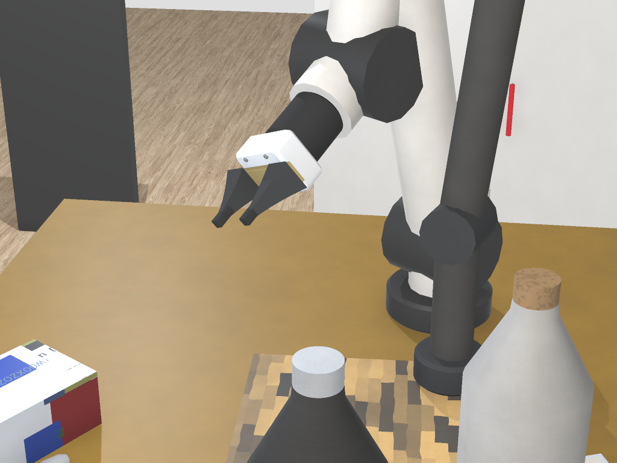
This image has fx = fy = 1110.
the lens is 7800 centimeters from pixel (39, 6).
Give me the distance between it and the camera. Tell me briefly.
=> I think there's been a mix-up: it looks like 279.9 centimeters, not 7800 centimeters.
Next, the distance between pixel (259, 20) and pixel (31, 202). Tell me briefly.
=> I get 243.9 centimeters.
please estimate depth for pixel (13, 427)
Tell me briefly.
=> The camera is 101.9 centimeters from pixel (13, 427).
